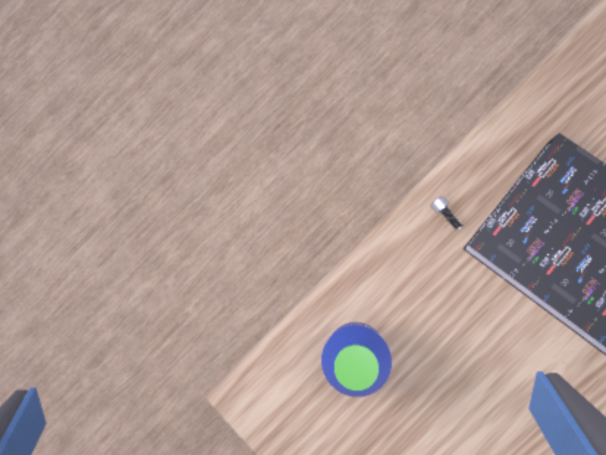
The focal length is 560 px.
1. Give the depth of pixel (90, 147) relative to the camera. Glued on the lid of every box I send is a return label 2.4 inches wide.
Around 56.5 inches
